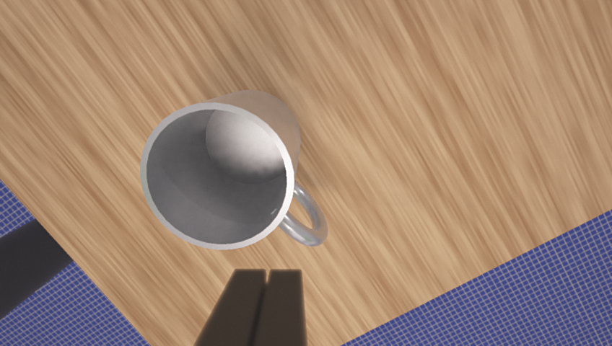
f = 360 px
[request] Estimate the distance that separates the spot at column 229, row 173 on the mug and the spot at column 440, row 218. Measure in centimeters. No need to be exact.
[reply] Roughly 17 centimeters
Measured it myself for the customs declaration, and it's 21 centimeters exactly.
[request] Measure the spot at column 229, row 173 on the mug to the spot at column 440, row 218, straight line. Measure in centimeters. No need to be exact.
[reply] 21 centimeters
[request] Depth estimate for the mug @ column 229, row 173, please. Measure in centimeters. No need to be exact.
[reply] Roughly 34 centimeters
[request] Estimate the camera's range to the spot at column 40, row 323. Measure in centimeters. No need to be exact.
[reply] Roughly 178 centimeters
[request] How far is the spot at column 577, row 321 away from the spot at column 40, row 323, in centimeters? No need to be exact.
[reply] Roughly 262 centimeters
